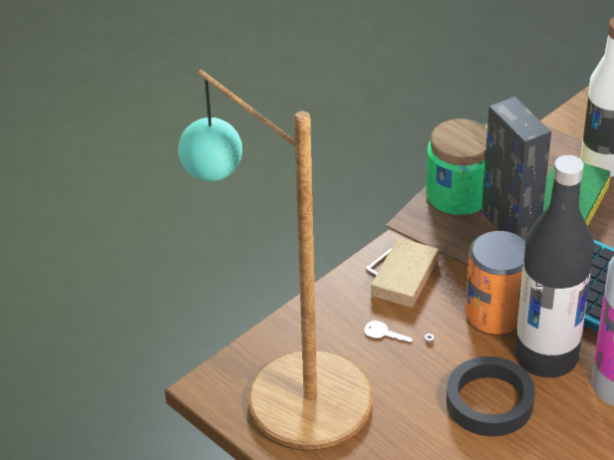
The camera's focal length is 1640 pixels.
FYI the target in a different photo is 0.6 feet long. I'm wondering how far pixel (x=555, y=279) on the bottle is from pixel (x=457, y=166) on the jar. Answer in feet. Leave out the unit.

1

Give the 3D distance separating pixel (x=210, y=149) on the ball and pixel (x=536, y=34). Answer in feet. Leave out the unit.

6.9

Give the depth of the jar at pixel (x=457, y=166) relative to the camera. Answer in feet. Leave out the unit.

6.8

